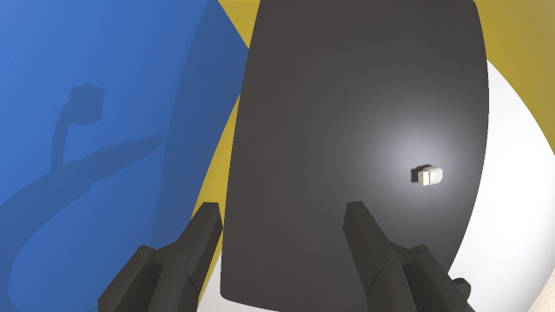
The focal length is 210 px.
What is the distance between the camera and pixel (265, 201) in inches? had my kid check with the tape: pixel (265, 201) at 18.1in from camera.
18.1
